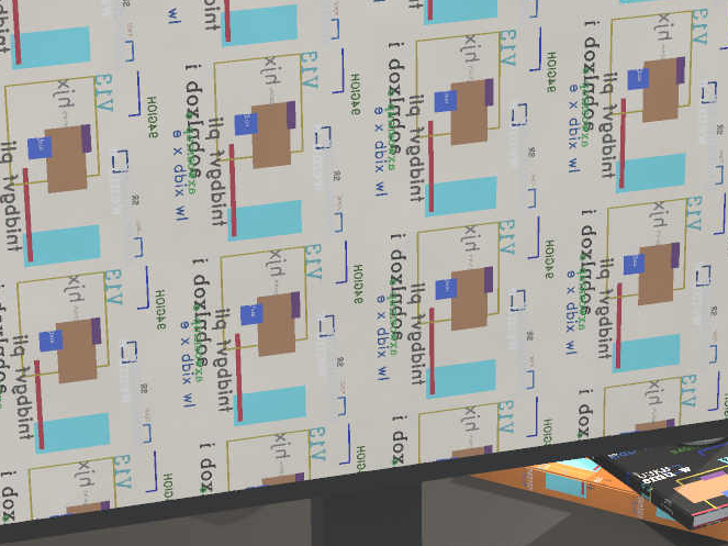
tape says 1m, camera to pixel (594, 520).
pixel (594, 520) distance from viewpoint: 1m
